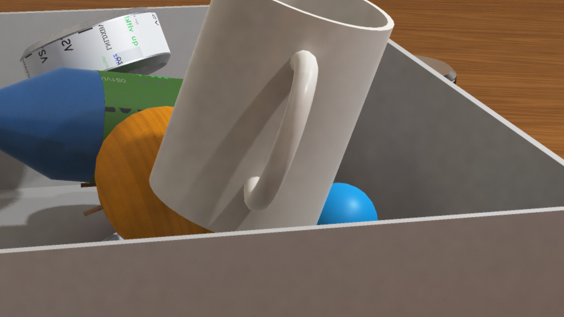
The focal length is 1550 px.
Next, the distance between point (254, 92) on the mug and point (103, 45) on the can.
221 millimeters
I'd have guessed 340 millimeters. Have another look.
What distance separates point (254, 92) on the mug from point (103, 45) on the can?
221 millimeters
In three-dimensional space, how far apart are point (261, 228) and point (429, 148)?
206 millimeters
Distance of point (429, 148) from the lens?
875 millimeters
